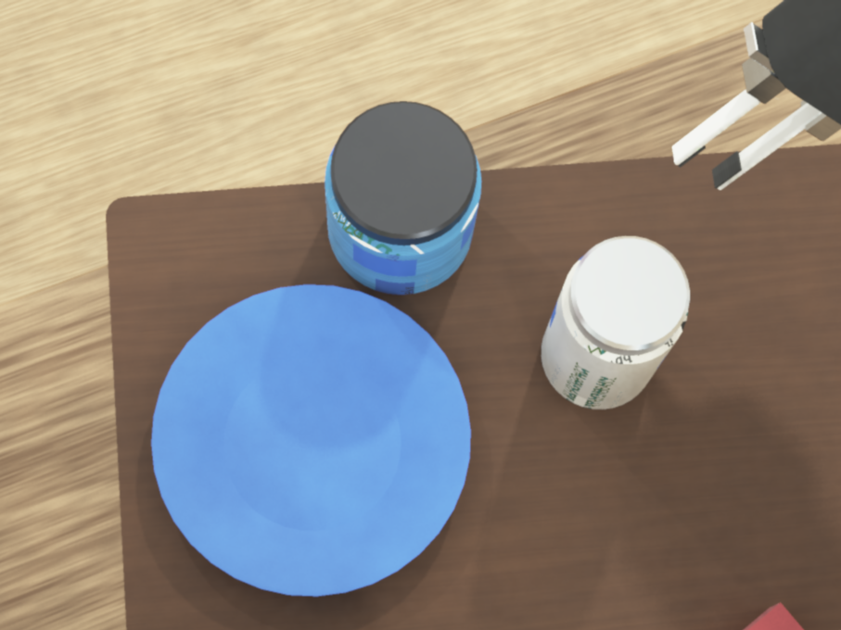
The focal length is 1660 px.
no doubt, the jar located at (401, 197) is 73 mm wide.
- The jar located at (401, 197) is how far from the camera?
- 774 mm
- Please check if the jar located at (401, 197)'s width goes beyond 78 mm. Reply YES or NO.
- NO
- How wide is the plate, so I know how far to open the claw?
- 155 mm
